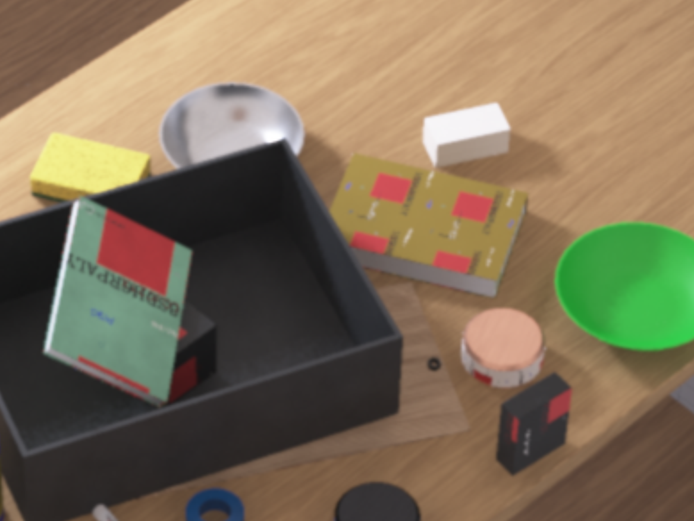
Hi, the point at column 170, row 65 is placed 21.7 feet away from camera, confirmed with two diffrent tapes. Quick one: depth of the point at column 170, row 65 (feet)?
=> 21.7 feet
